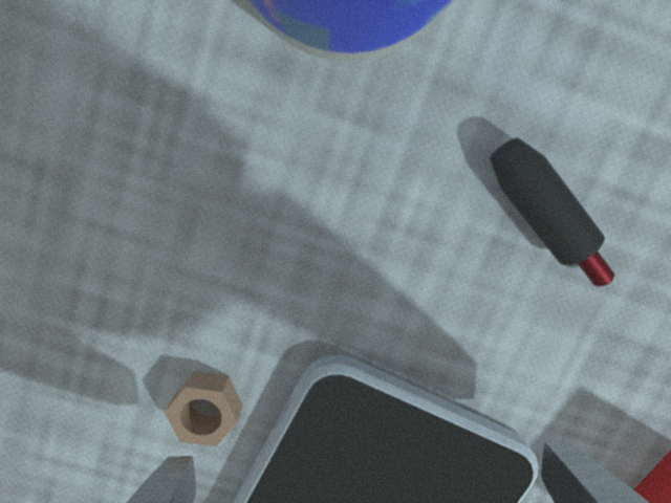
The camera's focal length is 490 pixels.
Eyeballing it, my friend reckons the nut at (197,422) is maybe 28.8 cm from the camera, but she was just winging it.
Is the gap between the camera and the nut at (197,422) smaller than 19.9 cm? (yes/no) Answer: yes
